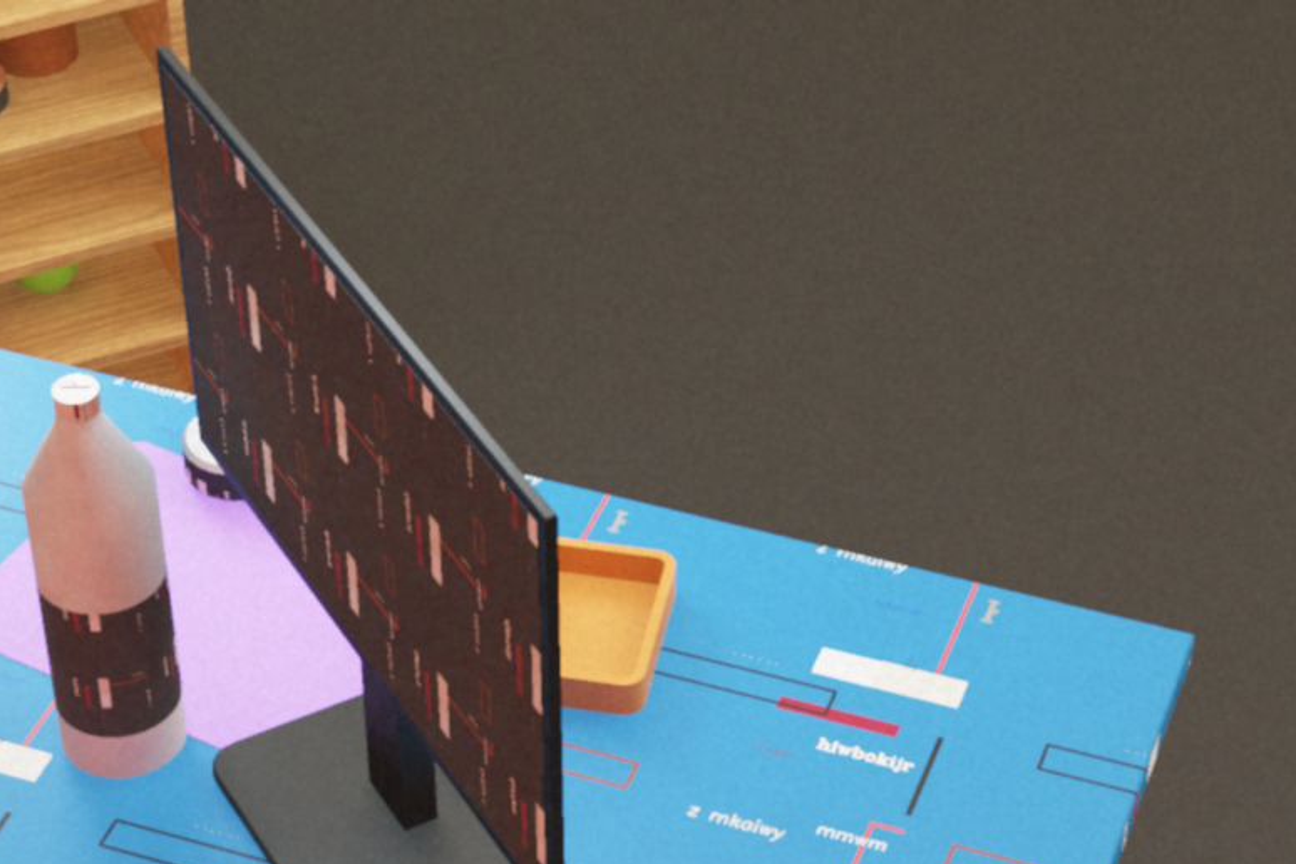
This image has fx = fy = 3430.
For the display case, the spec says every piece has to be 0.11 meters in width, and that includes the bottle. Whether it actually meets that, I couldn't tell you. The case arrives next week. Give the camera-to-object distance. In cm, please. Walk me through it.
True span ~ 8.5 cm
Endpoints: (38, 585), (166, 567)
Span in pixels = sqrt((166 - 38)**2 + (585 - 567)**2) = 129 px
Depth = focal length * true span / span in pixels = 3430 * 8.5 / 129 = 226.0 cm
